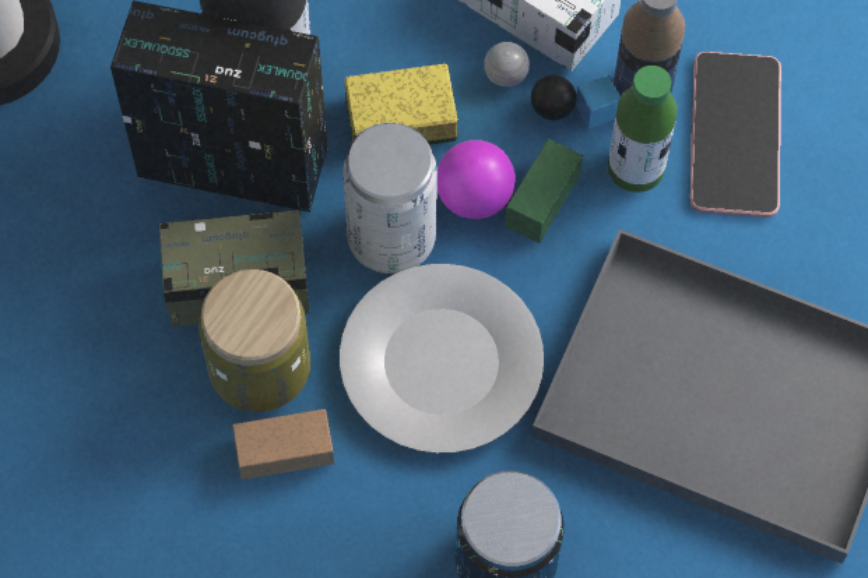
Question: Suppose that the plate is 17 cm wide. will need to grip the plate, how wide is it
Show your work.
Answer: True size ≈ 17.0 cm (given)
Answer: 17.0 cm
